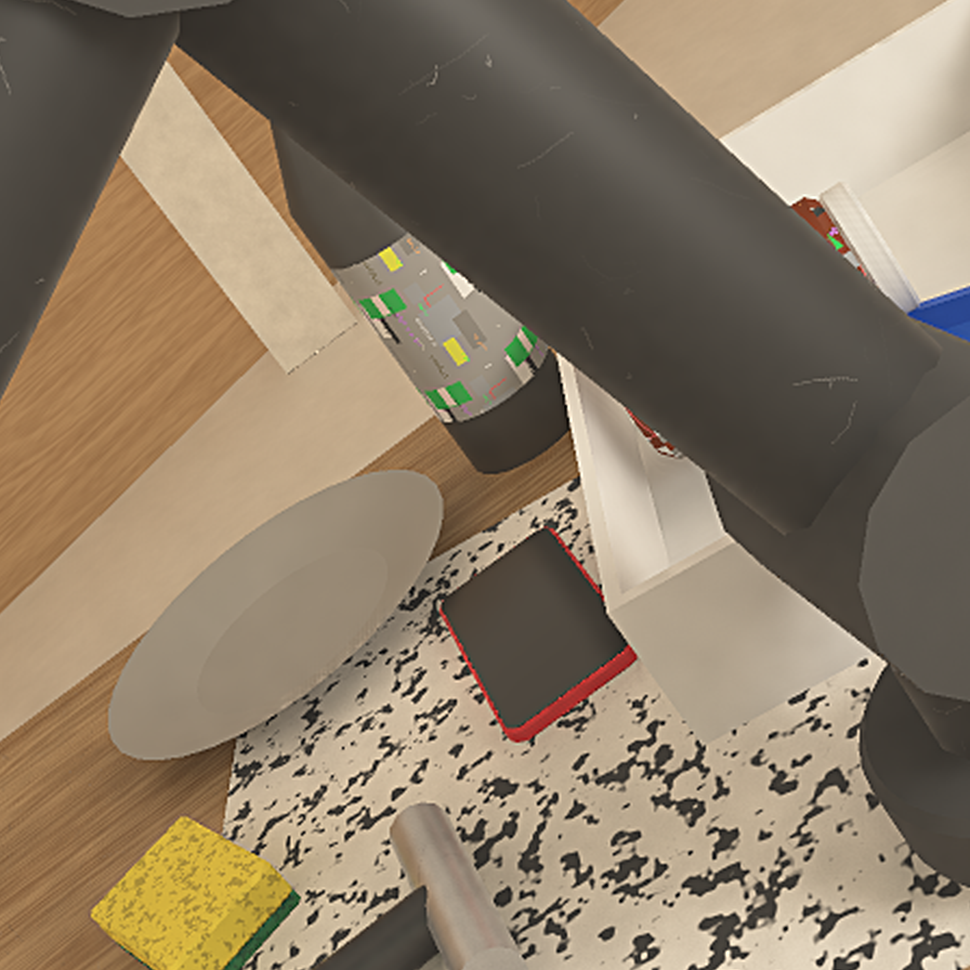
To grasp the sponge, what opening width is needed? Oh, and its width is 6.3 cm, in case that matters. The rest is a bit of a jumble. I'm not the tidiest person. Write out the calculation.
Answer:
Actual size: about 6.3 cm (given)
So the width is 6.3 cm.
